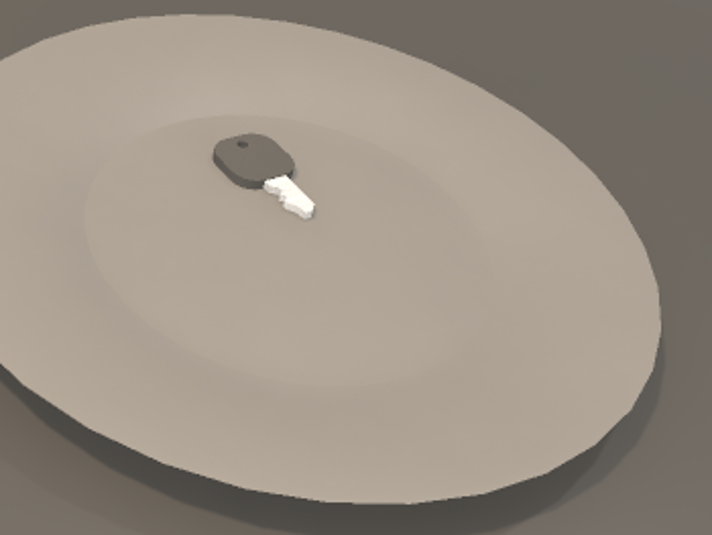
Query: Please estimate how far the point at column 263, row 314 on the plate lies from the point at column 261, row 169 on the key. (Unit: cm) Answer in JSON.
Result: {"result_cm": 6.6}
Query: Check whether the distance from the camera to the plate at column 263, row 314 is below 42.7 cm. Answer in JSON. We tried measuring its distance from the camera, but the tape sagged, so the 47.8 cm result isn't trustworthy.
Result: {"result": true}
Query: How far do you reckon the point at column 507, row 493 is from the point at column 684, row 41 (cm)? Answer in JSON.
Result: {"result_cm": 31.7}
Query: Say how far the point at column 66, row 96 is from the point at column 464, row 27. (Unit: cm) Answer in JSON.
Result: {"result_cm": 20.3}
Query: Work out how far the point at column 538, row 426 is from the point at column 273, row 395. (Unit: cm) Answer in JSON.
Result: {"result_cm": 7}
